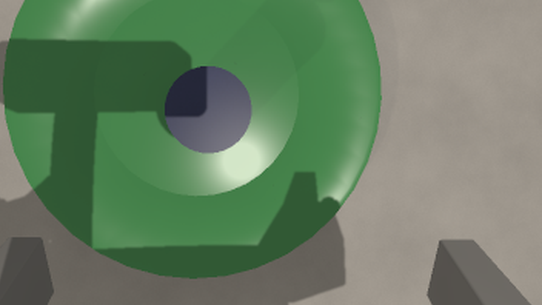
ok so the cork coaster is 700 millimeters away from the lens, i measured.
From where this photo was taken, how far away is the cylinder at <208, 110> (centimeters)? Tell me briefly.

Around 19.5 cm.

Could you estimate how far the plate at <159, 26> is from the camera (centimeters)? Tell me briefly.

Depth: 24.3 cm.

